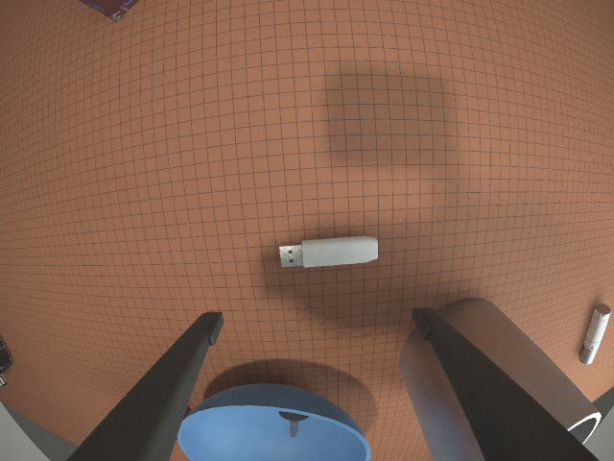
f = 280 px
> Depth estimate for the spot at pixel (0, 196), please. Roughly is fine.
Approximately 14 centimeters.
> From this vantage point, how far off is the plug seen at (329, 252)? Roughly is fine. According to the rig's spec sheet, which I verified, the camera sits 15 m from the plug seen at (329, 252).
15 m can't be right. It looks like about 15 centimeters.
